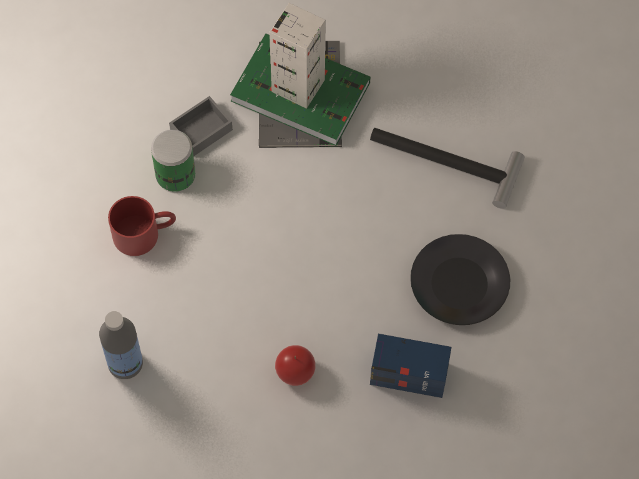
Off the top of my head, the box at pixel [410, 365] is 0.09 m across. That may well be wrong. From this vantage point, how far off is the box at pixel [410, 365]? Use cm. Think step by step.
Real size ≈ 12.8 cm
Opposite edges: (373, 359), (447, 372)
Size in pixels = √((447 − 373)² + (372 − 359)²) = 75 px
Focal length ≈ 1730 px
Distance from the camera = focal length × real size ÷ size in pixels = 1730 × 12.8 ÷ 75 = 295.3 cm
